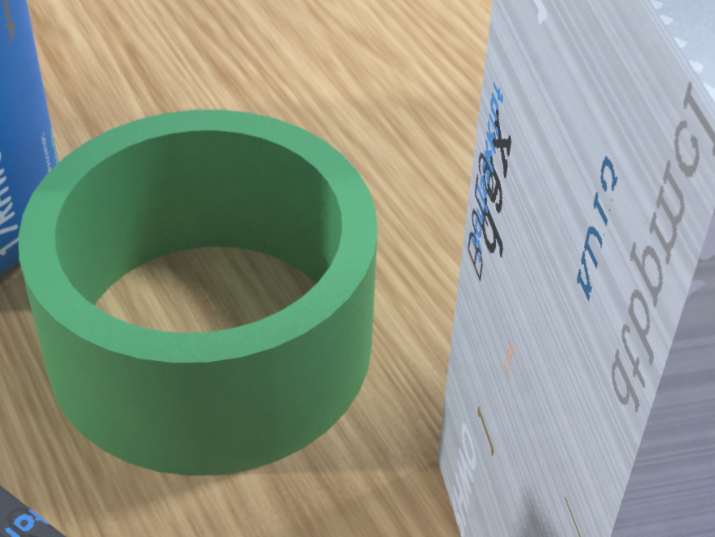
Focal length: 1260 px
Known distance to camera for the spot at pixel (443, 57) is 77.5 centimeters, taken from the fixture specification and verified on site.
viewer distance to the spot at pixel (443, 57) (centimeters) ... 77.5
